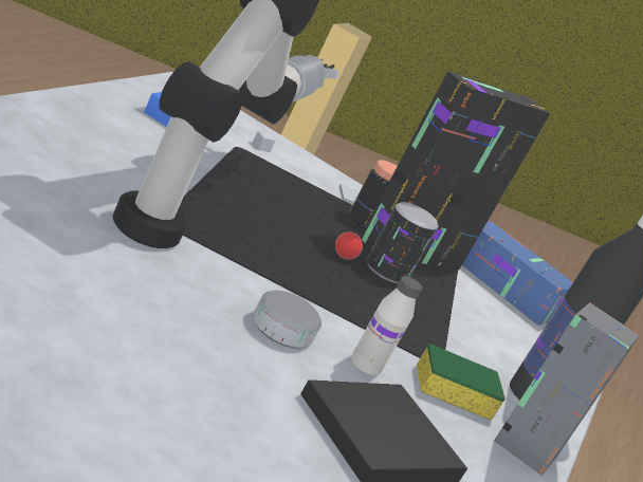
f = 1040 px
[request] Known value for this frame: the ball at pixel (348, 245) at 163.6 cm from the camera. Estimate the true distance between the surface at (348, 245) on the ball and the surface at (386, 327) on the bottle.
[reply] about 31 cm
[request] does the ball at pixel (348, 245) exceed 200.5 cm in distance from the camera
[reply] no
